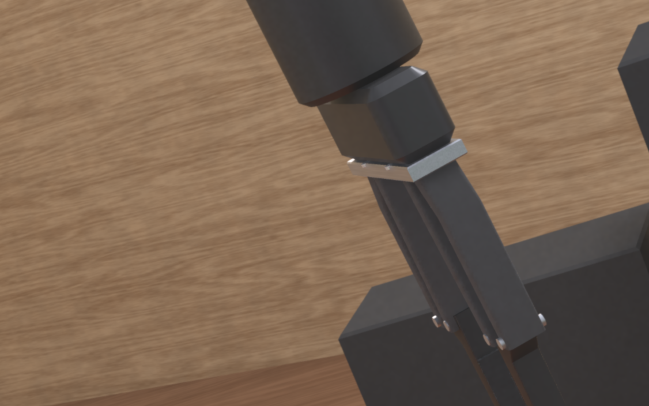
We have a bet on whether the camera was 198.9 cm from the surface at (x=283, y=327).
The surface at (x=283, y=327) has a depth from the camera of 386.5 cm.
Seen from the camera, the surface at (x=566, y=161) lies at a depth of 340.3 cm.
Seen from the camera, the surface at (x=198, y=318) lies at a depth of 396.6 cm.
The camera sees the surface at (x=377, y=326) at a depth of 255.8 cm.
